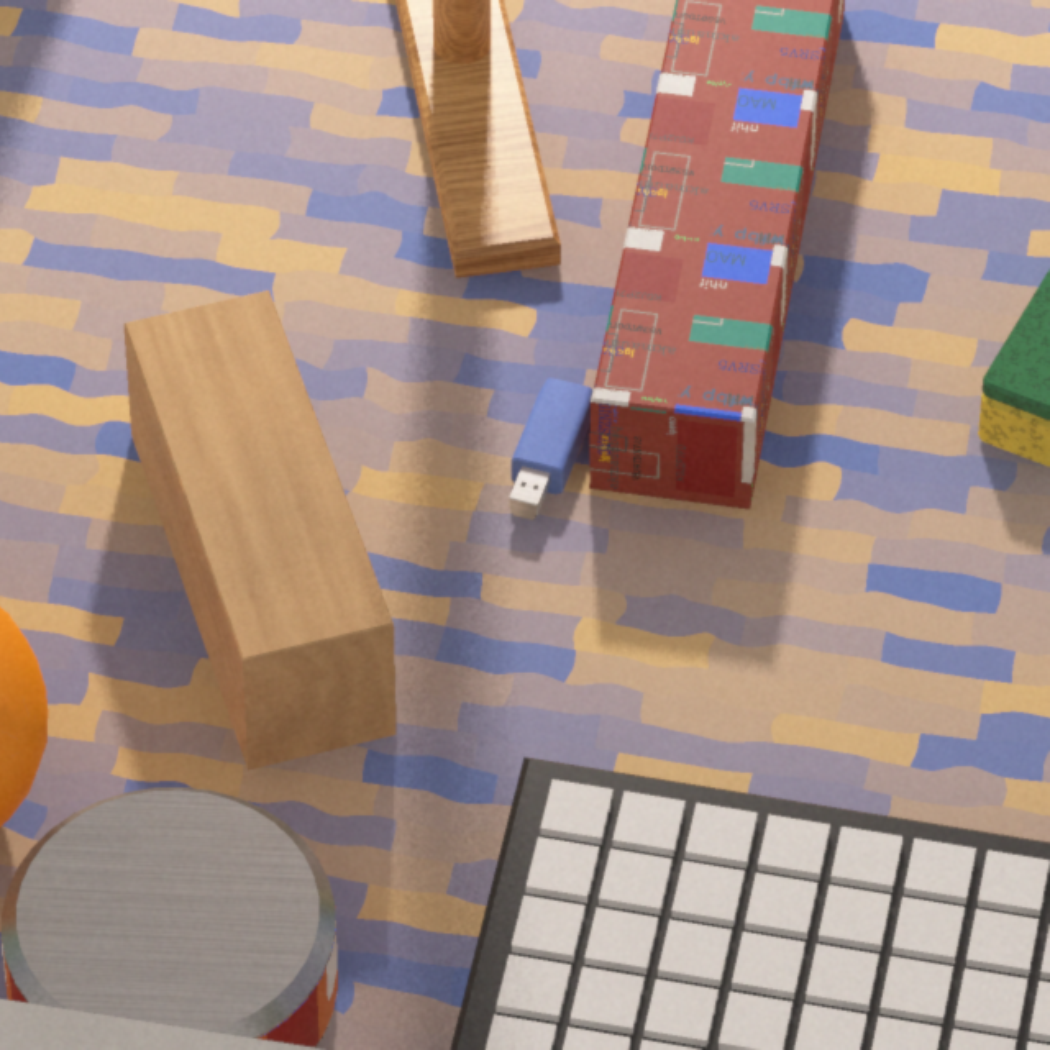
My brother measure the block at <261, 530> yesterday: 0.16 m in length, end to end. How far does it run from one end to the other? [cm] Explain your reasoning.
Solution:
Real size ~ 16.0 cm, as given
So the length is 16.0 cm.
